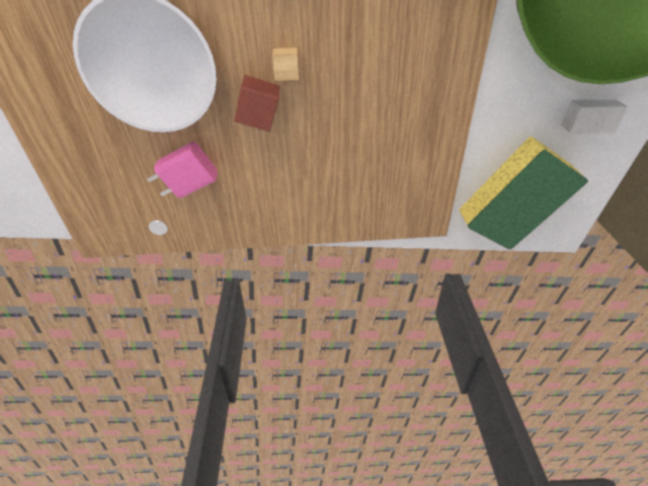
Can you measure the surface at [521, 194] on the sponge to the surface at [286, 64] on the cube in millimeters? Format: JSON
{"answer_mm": 268}

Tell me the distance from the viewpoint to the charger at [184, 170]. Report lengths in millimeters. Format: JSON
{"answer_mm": 388}

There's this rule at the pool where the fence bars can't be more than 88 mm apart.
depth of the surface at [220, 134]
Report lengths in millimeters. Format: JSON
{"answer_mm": 391}

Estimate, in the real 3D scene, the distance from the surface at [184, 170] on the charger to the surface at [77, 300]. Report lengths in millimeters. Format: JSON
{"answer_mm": 1634}

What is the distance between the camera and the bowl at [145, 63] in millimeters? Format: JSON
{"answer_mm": 343}

